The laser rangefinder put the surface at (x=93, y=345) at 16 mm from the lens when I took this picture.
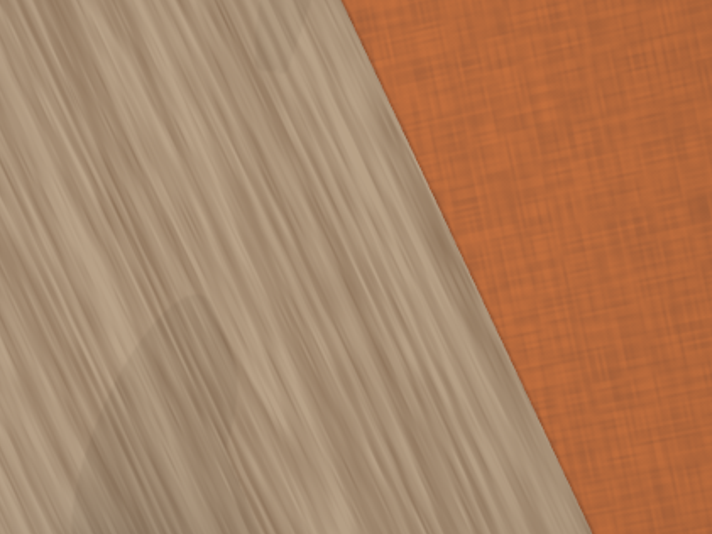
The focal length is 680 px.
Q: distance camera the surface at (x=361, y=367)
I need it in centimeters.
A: 16 centimetres.
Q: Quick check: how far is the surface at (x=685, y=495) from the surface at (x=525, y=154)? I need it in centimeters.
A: 8.7 centimetres.
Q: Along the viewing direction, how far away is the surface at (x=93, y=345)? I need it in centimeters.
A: I think there's been a mix-up: it looks like 16.4 centimetres, not 16 mm.
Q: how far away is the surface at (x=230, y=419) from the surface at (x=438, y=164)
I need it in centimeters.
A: 7.8 centimetres.
